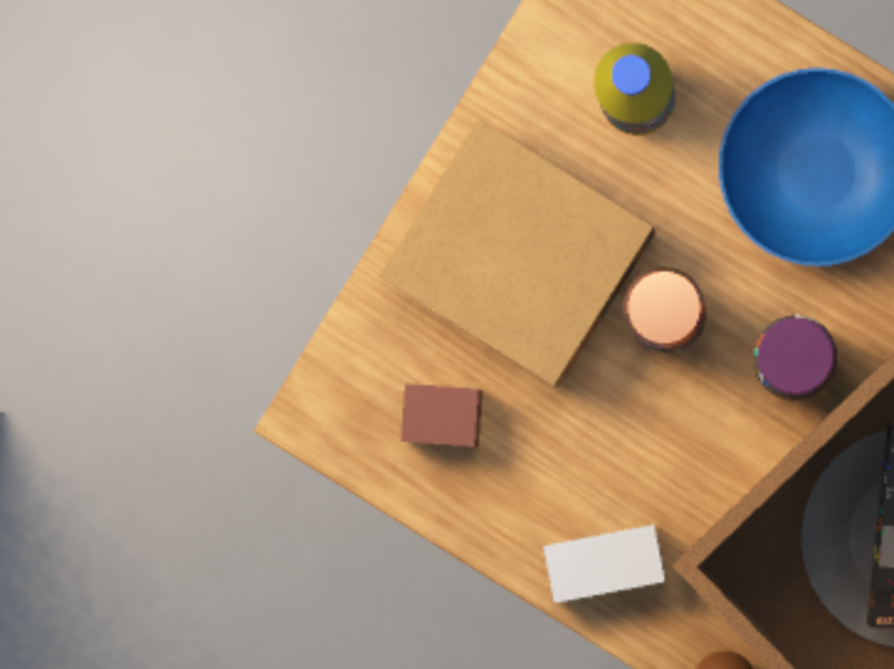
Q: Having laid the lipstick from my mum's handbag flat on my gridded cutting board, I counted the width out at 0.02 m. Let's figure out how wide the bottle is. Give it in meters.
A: Close to 0.06 m.
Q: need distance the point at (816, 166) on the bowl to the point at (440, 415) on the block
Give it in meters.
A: approx 0.38 m
